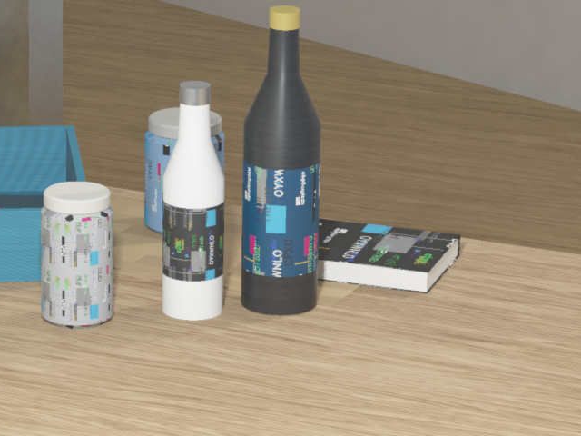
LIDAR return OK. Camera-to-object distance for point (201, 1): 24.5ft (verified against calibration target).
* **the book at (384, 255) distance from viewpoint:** 10.2ft
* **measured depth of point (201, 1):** 24.5ft
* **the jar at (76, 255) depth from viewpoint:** 9.6ft
